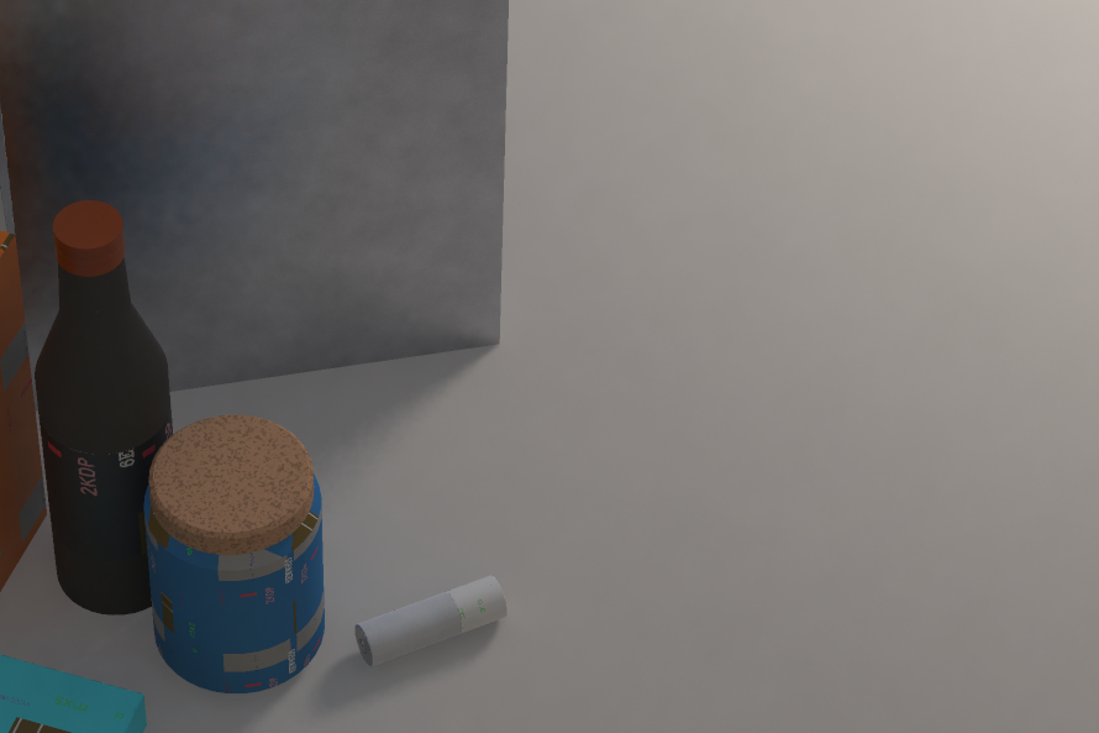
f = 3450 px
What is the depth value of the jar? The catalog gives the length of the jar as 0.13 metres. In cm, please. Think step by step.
Physical size ≈ 13.0 cm, as given
Edges: (230, 415), (237, 692)
Size in pixels = sqrt((237 - 230)^2 + (692 - 415)^2) = 277 px
Distance from the camera = focal length * physical size / size in pixels = 3450 * 13.0 / 277 = 161.9 cm
